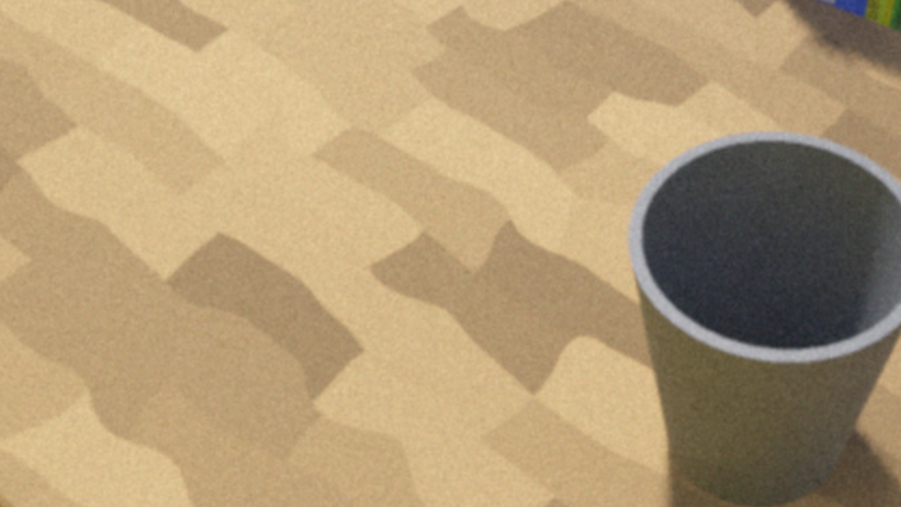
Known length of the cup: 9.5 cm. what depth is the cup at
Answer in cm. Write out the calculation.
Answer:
Physical size = 9.5 cm, as given
Edge pixels: (674, 457), (831, 143)
Size in pixels = √((831 - 674)² + (457 - 143)²) = 351 px
Focal length ≈ 1300 px
Depth = focal length × physical size / size in pixels = 1300 × 9.5 / 351 = 35.2 cm
